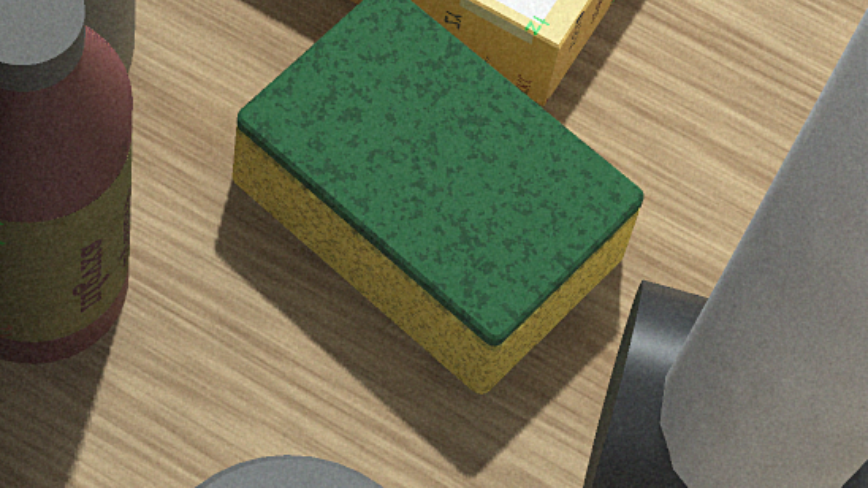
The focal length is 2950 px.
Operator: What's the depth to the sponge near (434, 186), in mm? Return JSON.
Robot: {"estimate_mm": 808}
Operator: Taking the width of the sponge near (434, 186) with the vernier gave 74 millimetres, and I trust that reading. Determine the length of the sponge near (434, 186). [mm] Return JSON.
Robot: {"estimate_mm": 106}
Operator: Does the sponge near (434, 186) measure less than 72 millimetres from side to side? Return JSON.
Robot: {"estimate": false}
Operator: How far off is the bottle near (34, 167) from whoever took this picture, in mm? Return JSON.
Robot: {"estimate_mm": 758}
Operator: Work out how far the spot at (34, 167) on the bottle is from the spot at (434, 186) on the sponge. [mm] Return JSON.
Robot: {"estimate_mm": 138}
